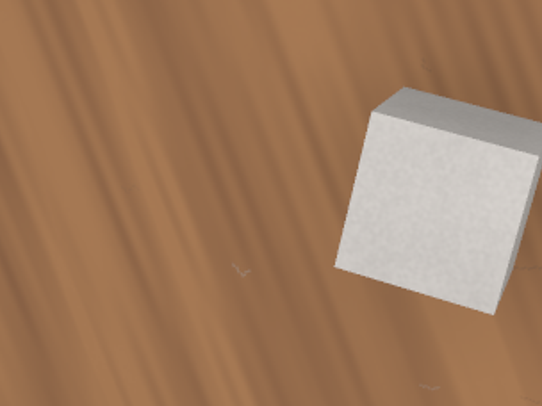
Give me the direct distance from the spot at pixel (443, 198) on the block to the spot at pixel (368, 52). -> 1.2 inches
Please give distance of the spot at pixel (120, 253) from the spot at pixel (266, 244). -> 1 inch
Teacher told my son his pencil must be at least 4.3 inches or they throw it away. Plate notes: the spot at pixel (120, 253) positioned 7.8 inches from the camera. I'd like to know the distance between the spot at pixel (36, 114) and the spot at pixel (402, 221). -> 2.6 inches
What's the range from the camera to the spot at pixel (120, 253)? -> 7.8 inches
